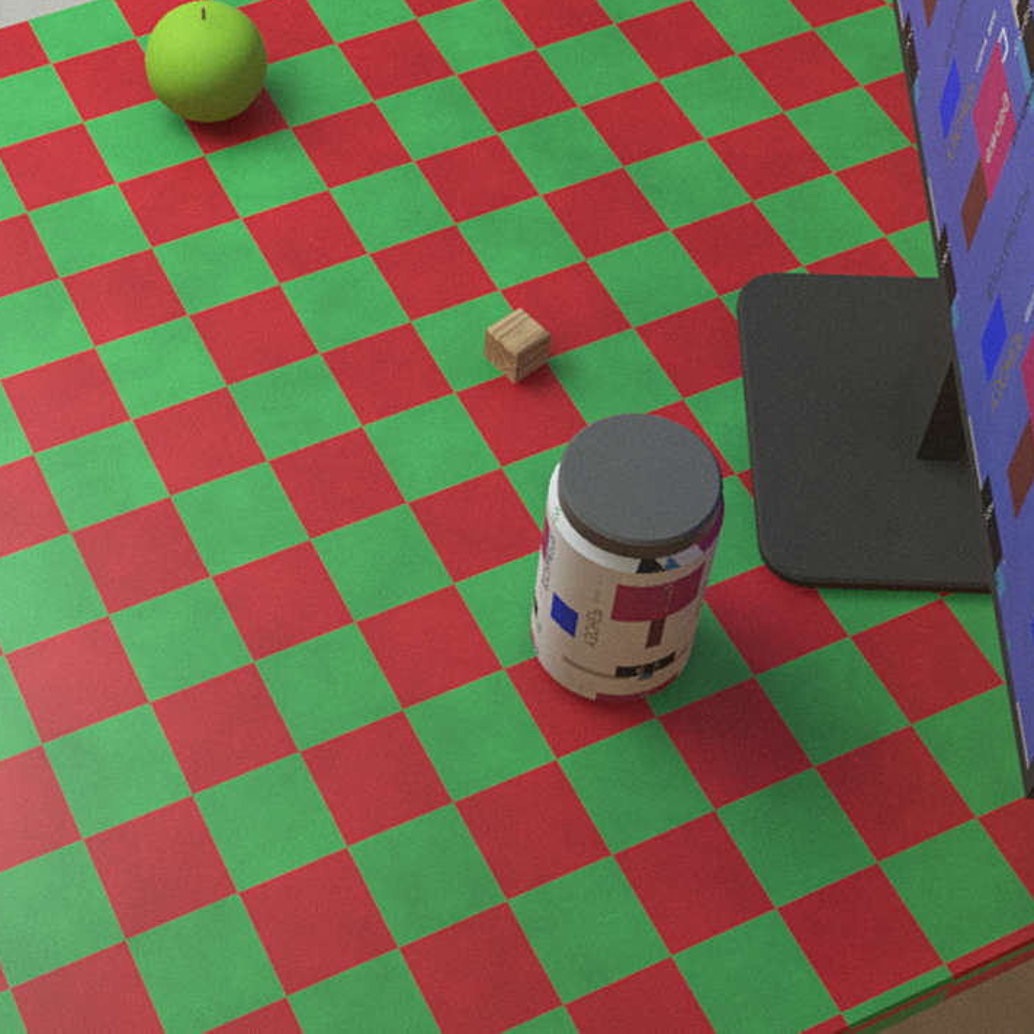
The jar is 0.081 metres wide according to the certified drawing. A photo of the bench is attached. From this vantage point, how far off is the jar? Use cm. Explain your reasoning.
Actual size ≈ 8.1 cm (as stated)
Edge pixels: (542, 536), (707, 578)
Size in pixels = √((707 − 542)² + (578 − 536)²) = 170 px
Focal length ≈ 2150 px
Distance from the camera = focal length × actual size ÷ size in pixels = 2150 × 8.1 ÷ 170 = 102.4 cm
